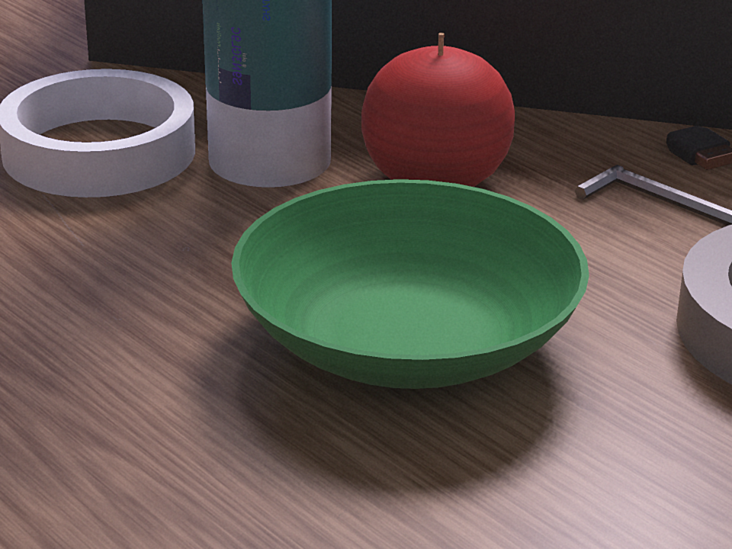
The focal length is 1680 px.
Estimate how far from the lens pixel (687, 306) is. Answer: 67.8 centimeters.
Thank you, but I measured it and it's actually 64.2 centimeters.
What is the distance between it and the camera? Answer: 64.2 centimeters.
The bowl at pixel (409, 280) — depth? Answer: 67.9 centimeters.
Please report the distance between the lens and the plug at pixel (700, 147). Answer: 77.8 centimeters.
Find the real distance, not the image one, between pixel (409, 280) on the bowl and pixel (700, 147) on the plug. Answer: 18 centimeters.
